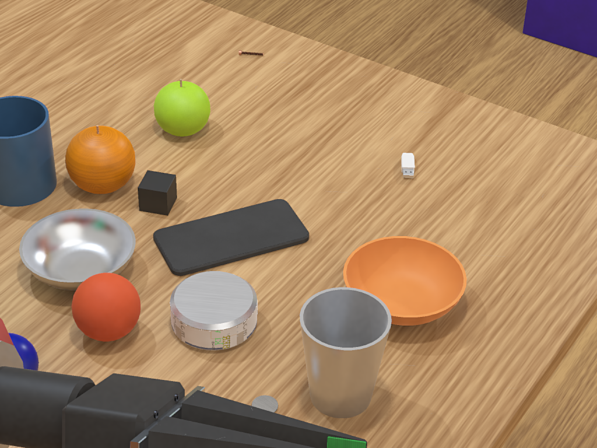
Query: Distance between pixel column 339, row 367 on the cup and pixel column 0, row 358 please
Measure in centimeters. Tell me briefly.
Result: I'd say 35.2 centimetres.
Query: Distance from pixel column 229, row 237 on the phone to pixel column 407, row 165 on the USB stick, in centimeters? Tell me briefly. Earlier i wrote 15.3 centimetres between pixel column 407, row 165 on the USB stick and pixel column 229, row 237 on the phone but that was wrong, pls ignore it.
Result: Somewhere around 23.9 centimetres.
